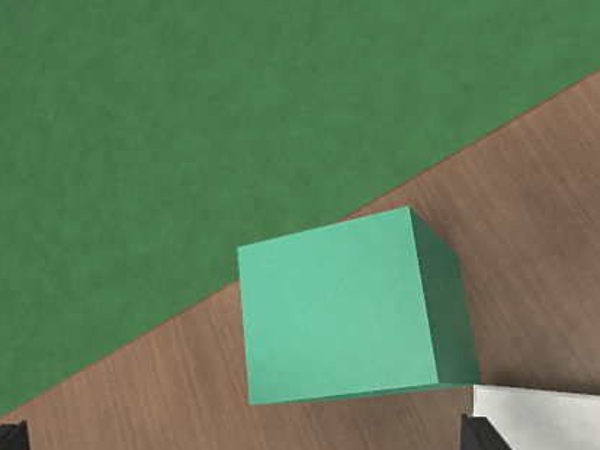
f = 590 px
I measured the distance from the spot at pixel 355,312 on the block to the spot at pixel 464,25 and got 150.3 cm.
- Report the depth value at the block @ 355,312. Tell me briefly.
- 17.5 cm from the camera.
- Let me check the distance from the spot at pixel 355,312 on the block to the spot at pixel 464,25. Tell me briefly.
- It comes to 150.3 cm.
